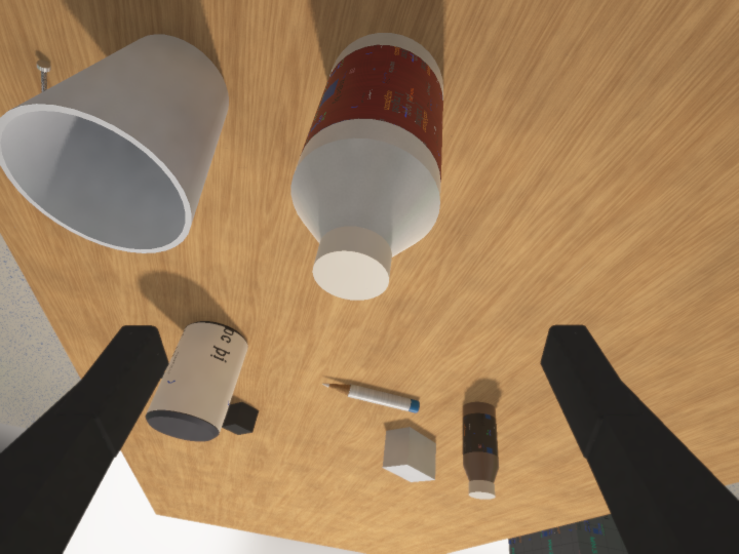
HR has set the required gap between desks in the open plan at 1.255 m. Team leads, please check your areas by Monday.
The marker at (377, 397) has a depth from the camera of 0.564 m.
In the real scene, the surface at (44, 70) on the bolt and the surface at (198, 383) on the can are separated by 0.291 m, point to point.
